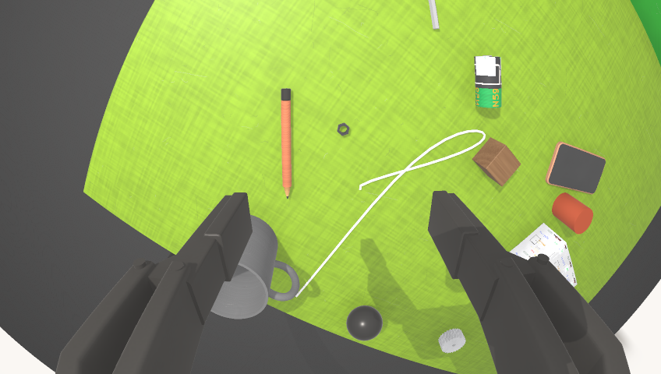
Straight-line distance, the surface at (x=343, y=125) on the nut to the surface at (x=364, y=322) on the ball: 28.1 cm.
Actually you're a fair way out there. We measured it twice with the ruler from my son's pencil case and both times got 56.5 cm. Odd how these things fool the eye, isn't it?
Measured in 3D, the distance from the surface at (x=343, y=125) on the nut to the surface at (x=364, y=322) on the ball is 56.5 cm.
